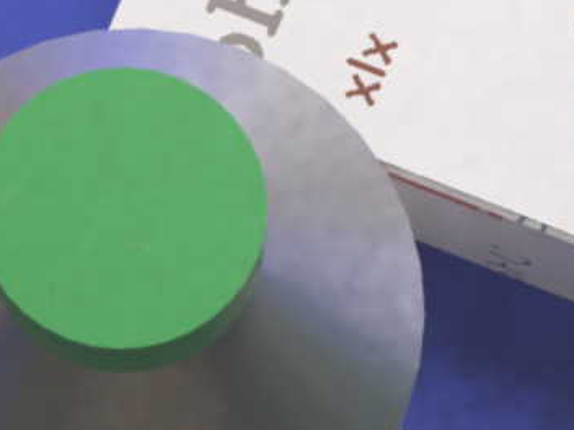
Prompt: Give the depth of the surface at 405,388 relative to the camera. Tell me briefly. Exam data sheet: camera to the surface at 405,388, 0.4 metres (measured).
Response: 0.4 metres, as you mentioned.

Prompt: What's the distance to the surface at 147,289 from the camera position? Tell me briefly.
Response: Depth: 0.35 metres.

